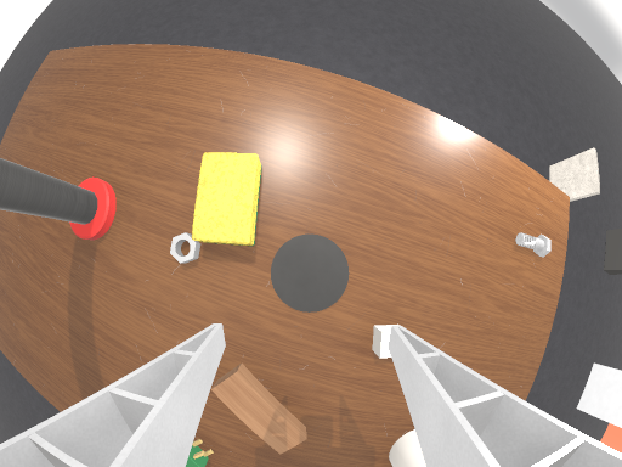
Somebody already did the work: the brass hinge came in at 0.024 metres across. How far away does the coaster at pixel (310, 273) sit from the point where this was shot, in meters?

0.31

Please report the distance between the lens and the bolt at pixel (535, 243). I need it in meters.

0.31

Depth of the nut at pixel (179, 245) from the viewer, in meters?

0.3

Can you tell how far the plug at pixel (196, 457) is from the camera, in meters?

0.25

